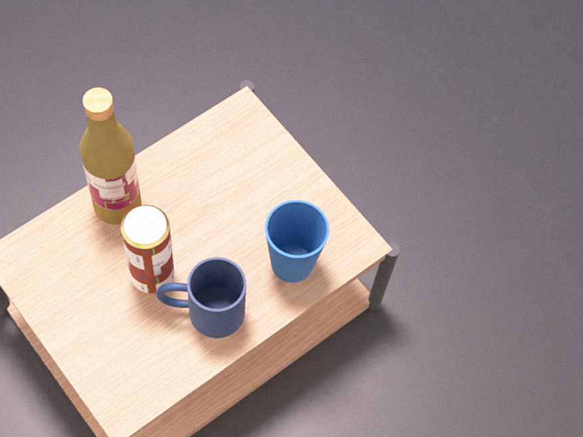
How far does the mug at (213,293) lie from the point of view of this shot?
~125.3 cm
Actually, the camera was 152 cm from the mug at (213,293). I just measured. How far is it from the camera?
152 cm
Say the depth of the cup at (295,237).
~153.8 cm
